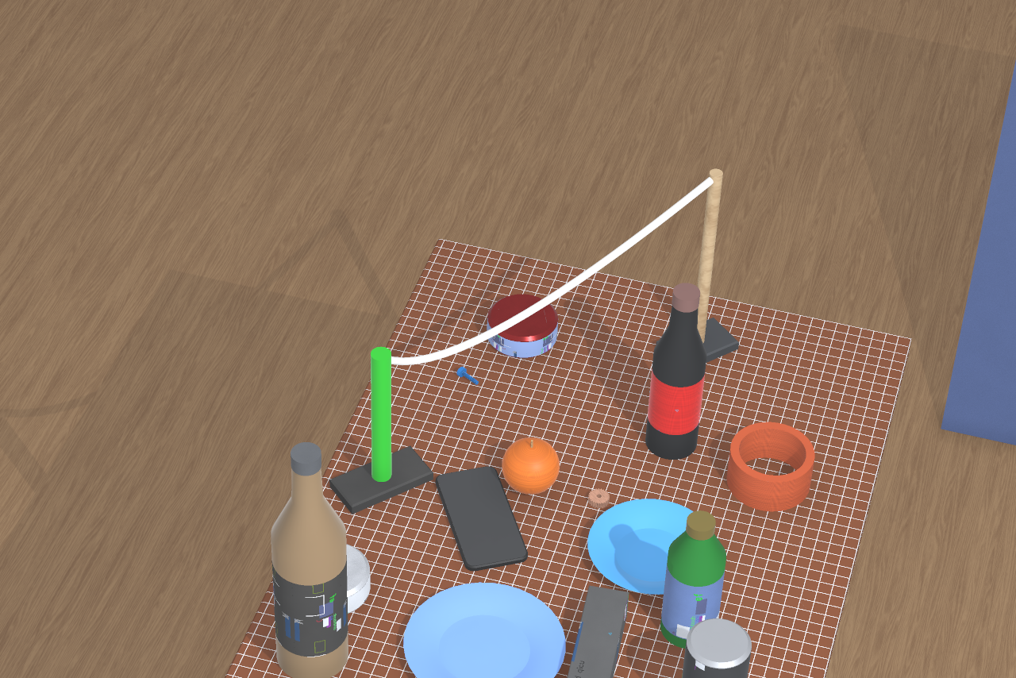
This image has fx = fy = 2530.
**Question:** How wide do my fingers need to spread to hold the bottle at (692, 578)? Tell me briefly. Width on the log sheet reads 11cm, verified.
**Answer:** 11cm

